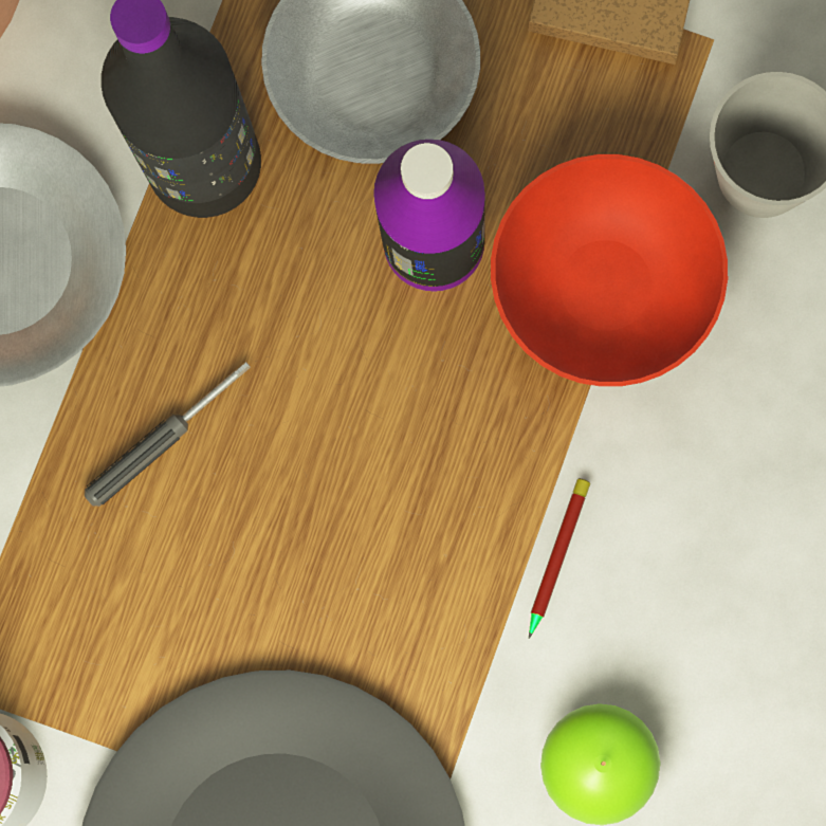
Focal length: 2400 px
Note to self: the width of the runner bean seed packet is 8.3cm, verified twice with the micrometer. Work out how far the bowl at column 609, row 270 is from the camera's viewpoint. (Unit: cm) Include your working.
Real span ≈ 15.0 cm
Opposite edges: (491, 270), (727, 270)
Span in the image = 727 - 491 = 236 px
Depth = focal length × real span / span in the image = 2400 × 15.0 / 236 = 152.5 cm
